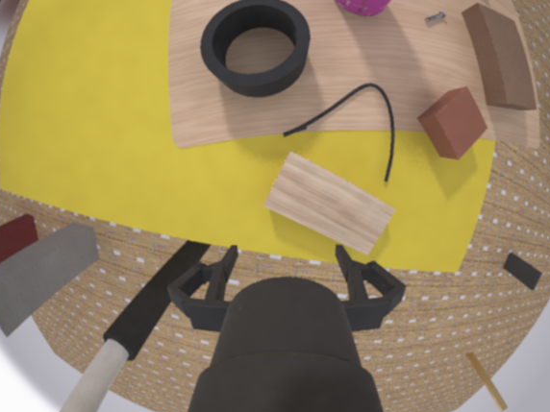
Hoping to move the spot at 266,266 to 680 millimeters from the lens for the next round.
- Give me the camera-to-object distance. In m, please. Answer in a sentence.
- It's about 1.238 m away.
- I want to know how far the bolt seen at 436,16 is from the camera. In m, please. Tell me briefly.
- Around 0.156 m.
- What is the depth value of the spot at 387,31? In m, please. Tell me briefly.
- Roughly 0.179 m from the viewpoint.
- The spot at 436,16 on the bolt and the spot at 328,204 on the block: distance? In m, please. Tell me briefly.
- Approximately 0.294 m.
